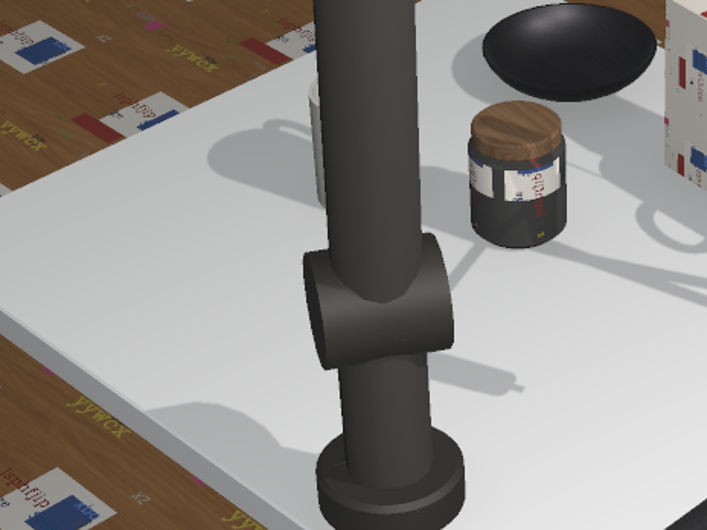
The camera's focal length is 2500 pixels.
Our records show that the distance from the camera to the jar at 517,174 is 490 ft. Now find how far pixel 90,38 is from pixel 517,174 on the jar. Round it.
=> 6 ft
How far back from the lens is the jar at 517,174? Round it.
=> It looks closer to 6 ft, so I'd double-check that 490 ft.
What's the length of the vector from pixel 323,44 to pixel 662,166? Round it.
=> 2 ft
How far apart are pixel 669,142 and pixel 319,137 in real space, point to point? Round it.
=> 1 ft
